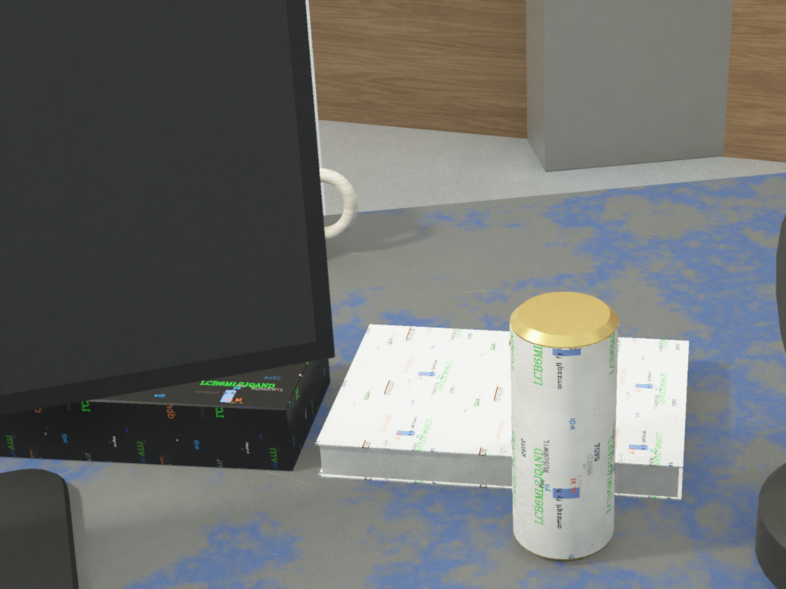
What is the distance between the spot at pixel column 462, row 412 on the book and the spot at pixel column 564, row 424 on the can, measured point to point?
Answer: 5.6 in
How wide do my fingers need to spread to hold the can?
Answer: 2 in
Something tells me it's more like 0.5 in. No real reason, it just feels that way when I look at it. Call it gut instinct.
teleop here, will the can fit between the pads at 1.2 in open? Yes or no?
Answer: no
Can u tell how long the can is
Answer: 5.5 in
